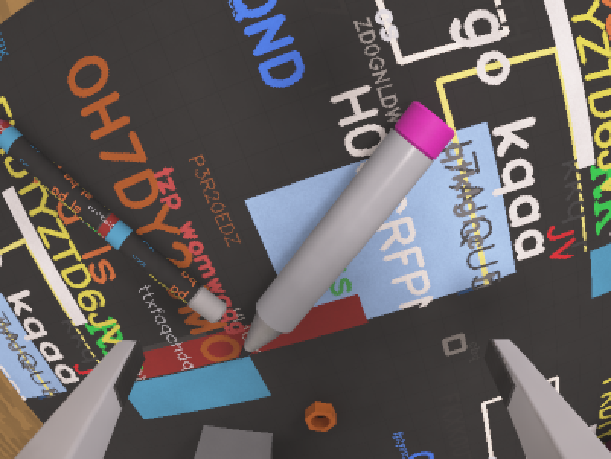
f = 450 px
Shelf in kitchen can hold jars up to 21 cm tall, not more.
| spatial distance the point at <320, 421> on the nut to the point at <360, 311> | 6 cm |
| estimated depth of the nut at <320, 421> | 20 cm |
